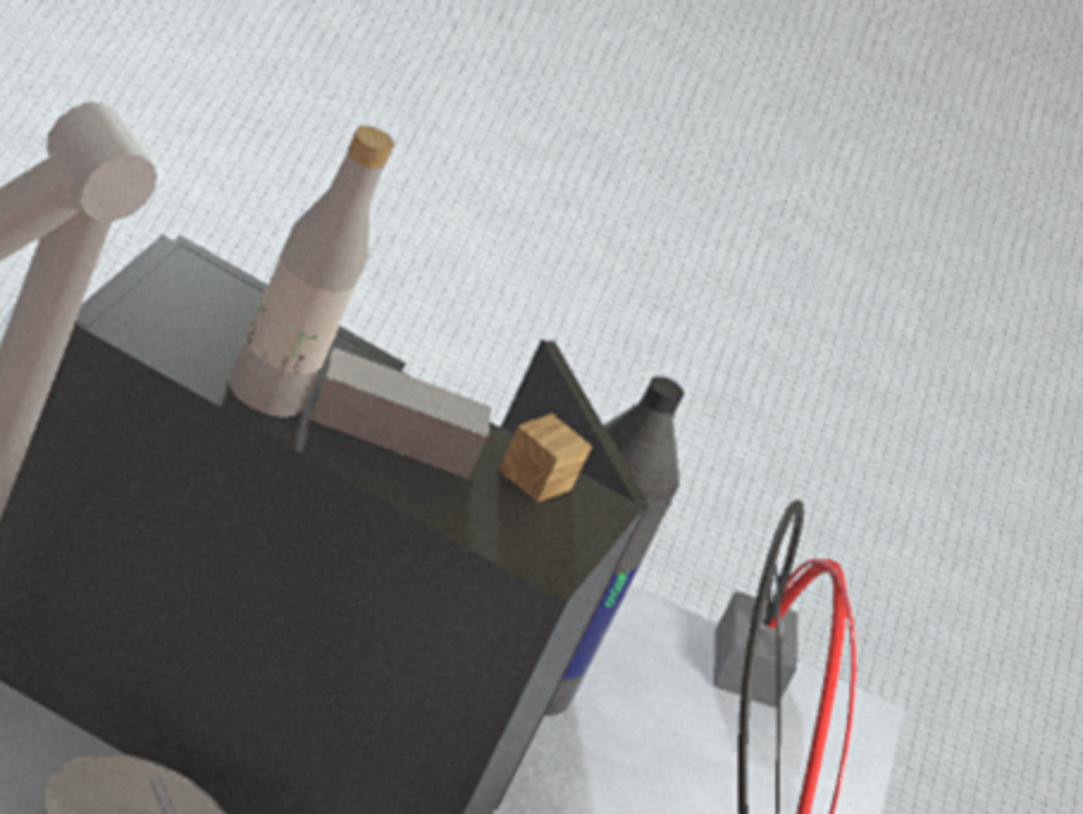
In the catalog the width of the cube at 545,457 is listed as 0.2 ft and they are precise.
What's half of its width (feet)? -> 0.1 ft
